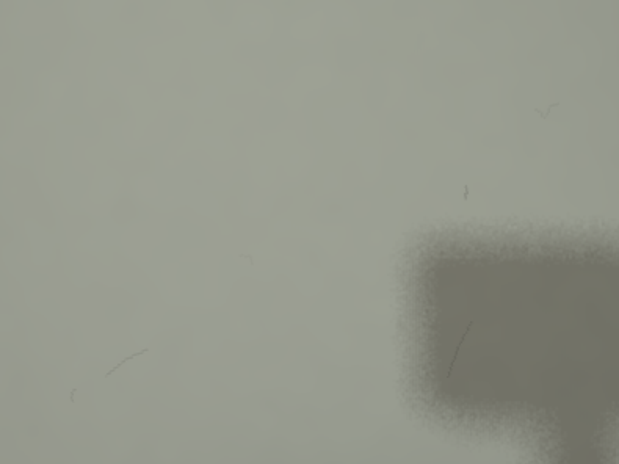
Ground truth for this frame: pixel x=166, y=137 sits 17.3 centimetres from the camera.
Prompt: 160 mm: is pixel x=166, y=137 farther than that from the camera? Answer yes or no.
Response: Yes.

